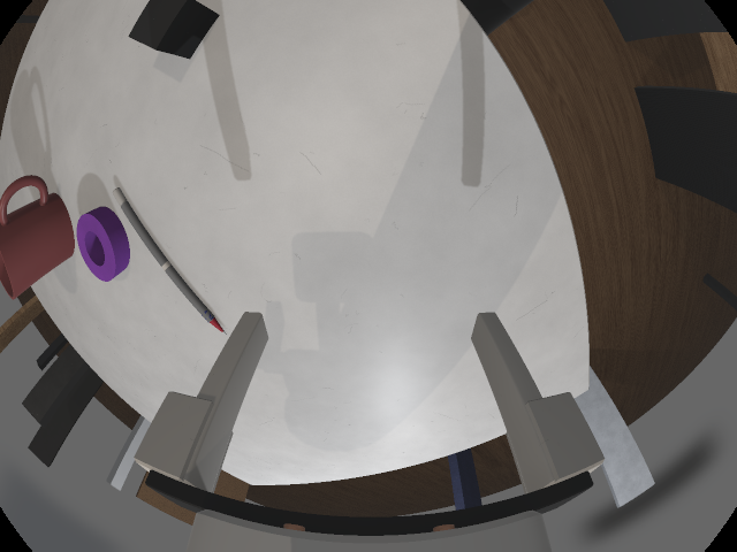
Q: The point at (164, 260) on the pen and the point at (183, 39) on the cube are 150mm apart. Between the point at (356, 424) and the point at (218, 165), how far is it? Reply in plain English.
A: The Euclidean distance from the point at (218, 165) to the point at (356, 424) measures 263mm.
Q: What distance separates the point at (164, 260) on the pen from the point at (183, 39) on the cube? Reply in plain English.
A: A string stretched from the point at (164, 260) on the pen to the point at (183, 39) on the cube would measure 150mm.
